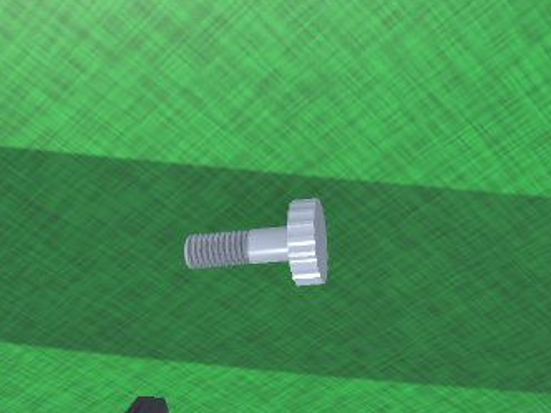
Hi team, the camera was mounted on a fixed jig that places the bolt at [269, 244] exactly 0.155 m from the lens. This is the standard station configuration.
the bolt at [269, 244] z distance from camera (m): 0.155
